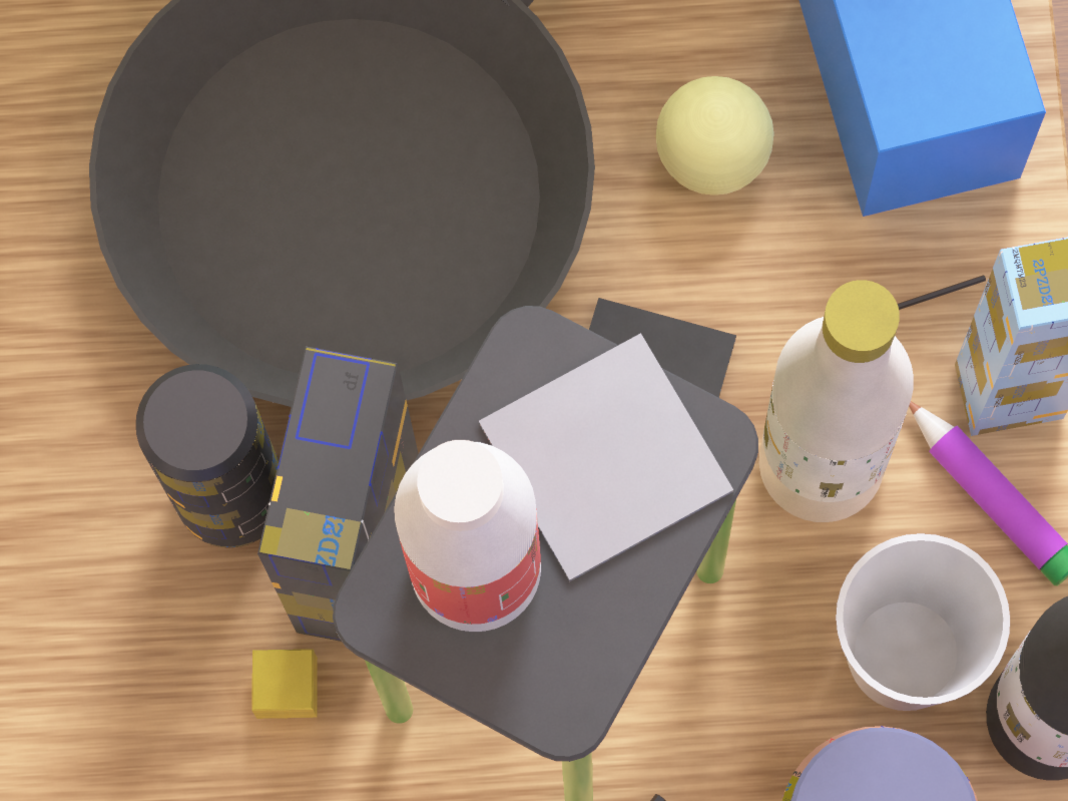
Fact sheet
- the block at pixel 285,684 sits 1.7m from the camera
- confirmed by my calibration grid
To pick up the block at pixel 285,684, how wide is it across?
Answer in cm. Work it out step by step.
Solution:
Depth ≈ 170.0 cm (given)
Endpoints: (252, 683), (317, 683)
Apparent size = 317 − 252 = 65 px
Focal length ≈ 3010 px
True size = depth × apparent size / focal length = 170.0 × 65 / 3010 = 3.7 cm
